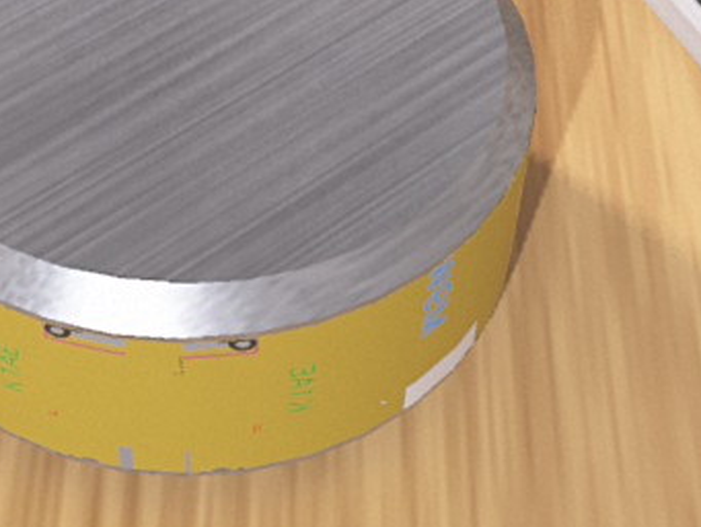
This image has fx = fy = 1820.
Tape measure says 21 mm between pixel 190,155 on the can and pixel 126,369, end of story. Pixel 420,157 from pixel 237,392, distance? Around 28 mm
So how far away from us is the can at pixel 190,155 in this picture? Around 169 mm
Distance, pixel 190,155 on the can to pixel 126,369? 21 mm
